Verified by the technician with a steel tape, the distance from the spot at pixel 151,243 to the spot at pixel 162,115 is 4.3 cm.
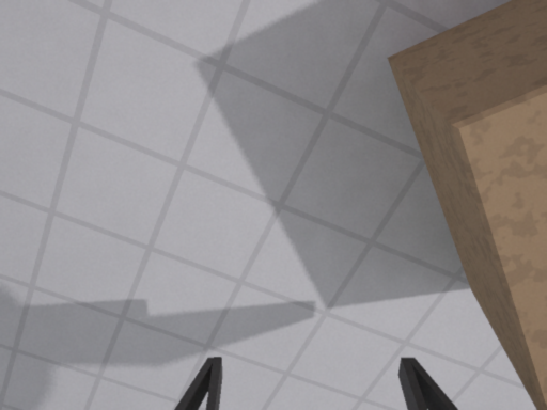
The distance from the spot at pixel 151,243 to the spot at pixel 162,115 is 4.3 cm.
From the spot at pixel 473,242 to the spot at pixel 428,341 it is 7.6 cm.
